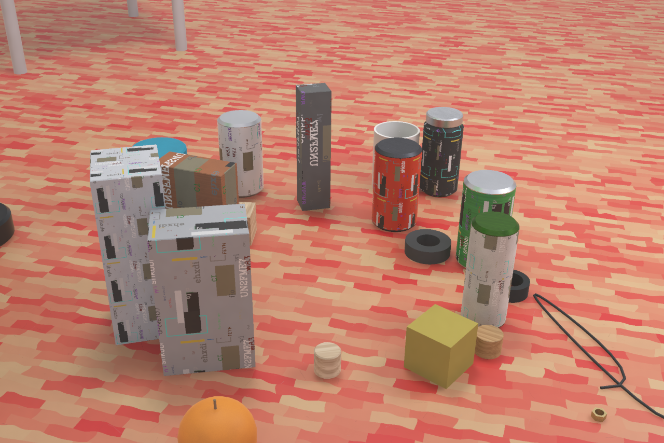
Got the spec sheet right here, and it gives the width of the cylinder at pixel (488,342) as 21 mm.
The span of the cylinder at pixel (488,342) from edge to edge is 21 mm.
